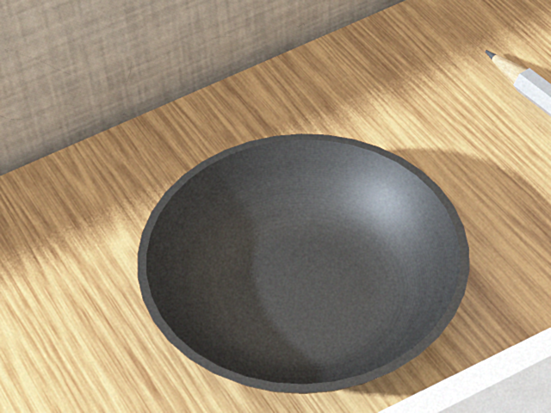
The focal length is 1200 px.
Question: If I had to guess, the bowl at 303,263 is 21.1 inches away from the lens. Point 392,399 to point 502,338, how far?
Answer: 1.7 inches

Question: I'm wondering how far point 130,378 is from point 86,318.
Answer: 1.2 inches

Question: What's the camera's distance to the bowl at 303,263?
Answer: 16.2 inches

